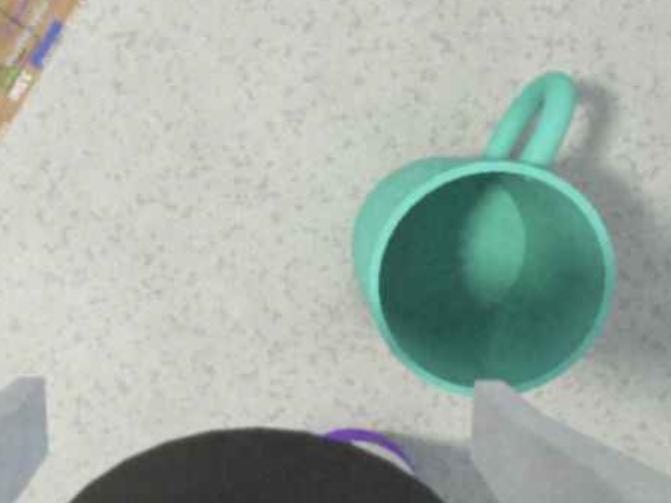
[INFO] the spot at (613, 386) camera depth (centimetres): 34
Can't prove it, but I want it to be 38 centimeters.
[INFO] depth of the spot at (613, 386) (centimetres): 34
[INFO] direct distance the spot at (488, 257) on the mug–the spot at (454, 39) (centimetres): 9
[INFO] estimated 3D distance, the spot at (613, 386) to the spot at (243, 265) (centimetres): 18
